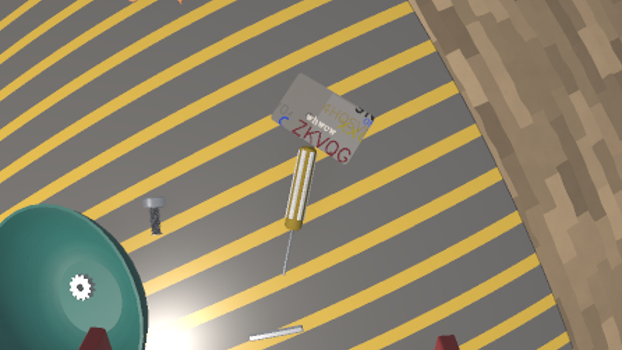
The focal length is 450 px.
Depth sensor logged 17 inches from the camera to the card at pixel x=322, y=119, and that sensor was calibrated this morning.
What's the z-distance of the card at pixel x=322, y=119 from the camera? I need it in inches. The depth is 17 inches.
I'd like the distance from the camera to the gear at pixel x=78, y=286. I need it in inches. The camera is 16.9 inches from the gear at pixel x=78, y=286.
